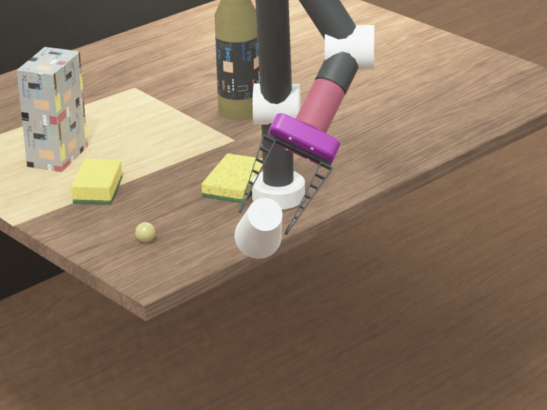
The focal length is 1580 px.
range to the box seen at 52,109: 8.5ft
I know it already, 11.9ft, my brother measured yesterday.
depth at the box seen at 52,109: 11.9ft
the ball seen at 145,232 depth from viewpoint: 11.1ft
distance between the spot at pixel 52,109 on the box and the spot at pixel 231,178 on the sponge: 1.5ft
